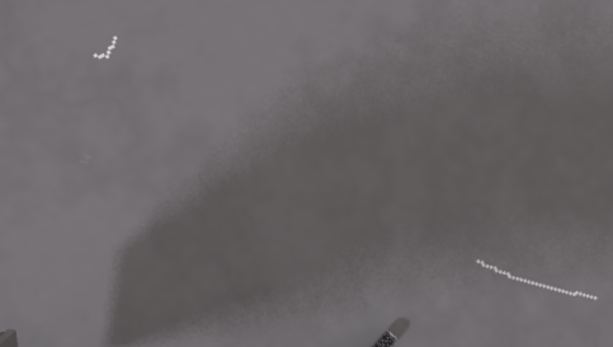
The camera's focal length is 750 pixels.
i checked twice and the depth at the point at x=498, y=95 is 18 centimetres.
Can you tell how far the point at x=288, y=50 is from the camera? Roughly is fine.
18 centimetres

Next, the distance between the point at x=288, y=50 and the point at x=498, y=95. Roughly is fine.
5 centimetres

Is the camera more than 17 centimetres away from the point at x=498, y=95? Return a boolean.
true

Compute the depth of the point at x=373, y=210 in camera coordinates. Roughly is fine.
18 centimetres

